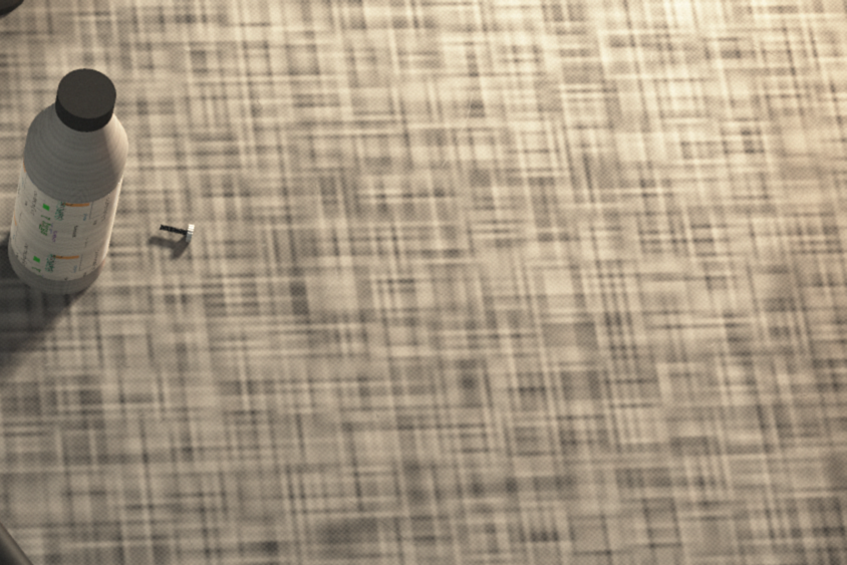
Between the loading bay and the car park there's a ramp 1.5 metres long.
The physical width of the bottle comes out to 0.05 metres.
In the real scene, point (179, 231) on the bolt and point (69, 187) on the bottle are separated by 0.13 metres, point to point.
